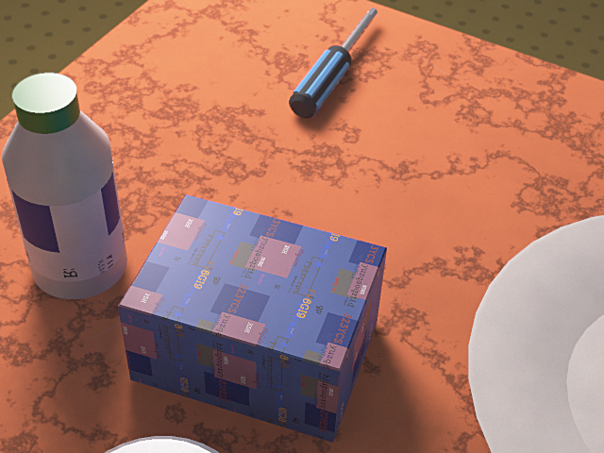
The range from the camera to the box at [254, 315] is 18 in.
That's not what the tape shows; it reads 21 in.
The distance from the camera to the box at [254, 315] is 21 in.
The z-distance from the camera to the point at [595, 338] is 24.2 in.
